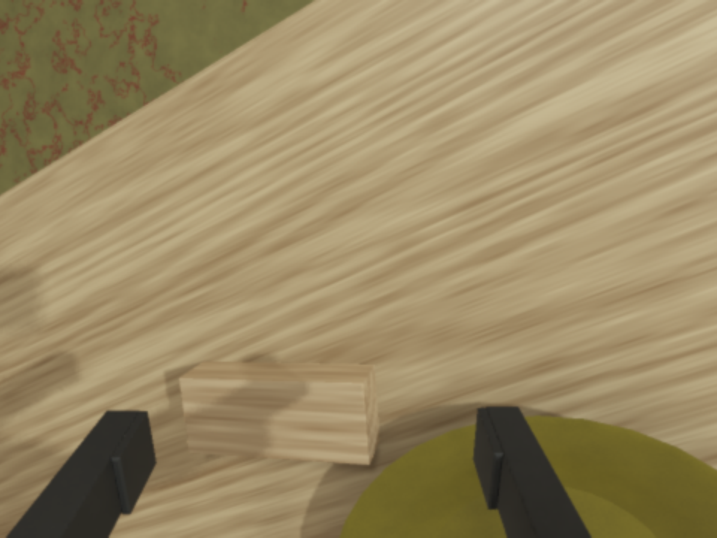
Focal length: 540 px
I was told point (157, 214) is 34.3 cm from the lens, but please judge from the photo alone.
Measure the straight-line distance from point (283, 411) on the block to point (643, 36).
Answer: 20 cm
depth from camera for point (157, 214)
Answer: 25.2 cm
